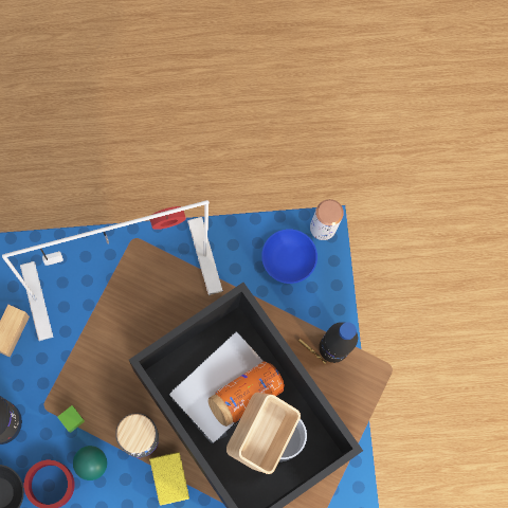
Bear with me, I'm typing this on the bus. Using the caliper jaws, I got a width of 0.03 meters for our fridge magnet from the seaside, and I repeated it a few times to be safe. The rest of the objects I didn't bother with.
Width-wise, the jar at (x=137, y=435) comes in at 0.08 meters.
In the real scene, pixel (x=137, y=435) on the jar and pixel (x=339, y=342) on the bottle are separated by 0.41 meters, point to point.
